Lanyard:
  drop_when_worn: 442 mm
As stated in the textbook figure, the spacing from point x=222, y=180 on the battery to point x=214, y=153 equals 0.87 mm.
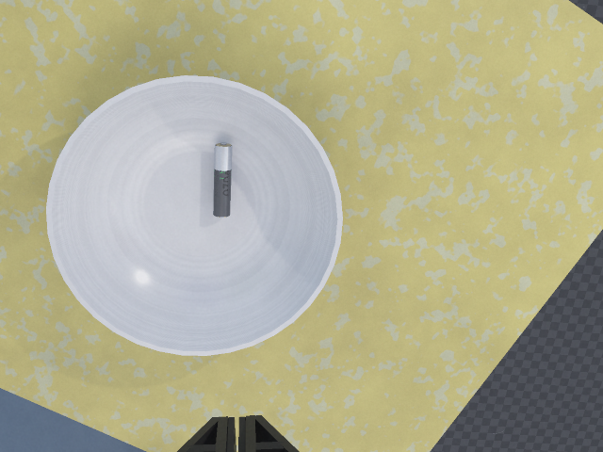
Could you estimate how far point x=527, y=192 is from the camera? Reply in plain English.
409 mm from the camera.
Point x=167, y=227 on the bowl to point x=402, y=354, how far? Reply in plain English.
Estimated: 186 mm.
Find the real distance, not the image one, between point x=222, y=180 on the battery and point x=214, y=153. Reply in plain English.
That 0.87 mm doesn't fit this picture. I'd estimate 19 mm.
